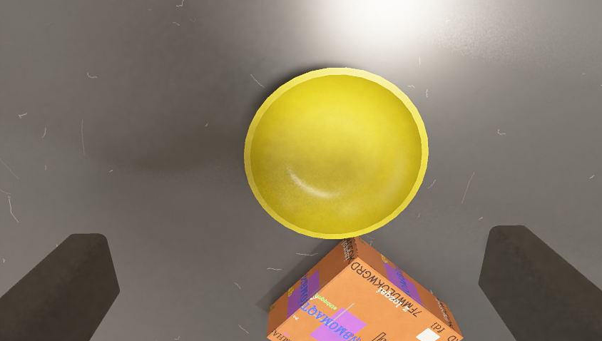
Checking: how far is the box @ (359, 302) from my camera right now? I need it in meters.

0.207

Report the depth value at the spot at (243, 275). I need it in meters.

0.232

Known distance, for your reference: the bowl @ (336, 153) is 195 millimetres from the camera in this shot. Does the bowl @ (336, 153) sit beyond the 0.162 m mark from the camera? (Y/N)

Y

